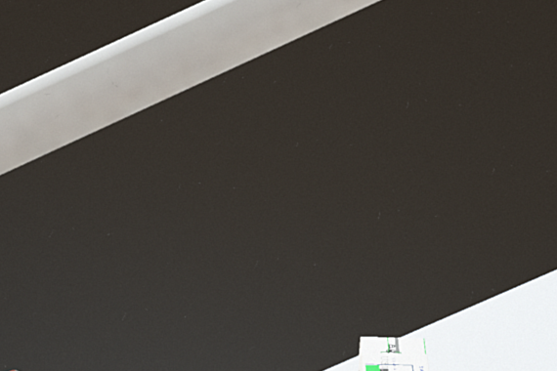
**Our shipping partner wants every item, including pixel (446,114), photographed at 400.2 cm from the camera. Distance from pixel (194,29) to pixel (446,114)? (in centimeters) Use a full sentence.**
The segment joining pixel (446,114) and pixel (194,29) has a length of 256.2 cm.

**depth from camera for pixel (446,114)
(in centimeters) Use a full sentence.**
Pixel (446,114) sits 354.5 cm from the camera.

